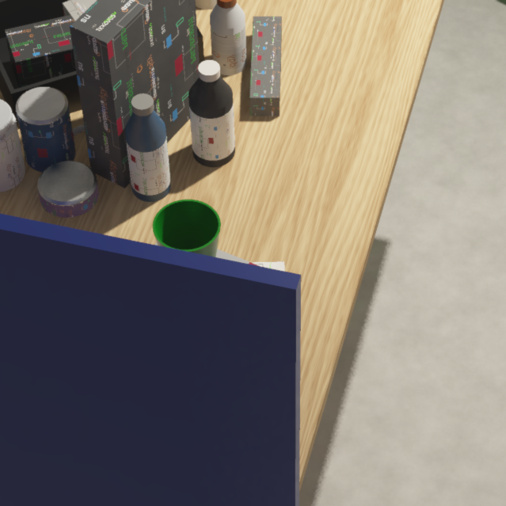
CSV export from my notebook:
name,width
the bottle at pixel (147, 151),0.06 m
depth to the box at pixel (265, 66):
2.71 m
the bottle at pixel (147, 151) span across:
0.06 m
